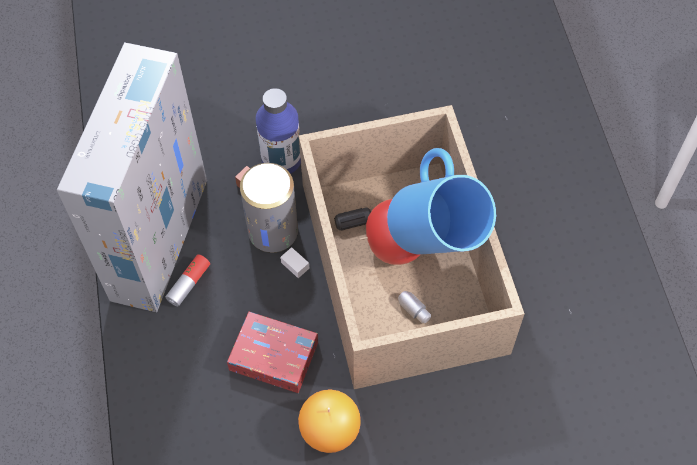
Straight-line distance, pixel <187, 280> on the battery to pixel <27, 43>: 5.2ft.
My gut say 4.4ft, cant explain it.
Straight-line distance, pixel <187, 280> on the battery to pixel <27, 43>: 5.2ft.
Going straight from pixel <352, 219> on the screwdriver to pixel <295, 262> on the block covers 0.3ft.
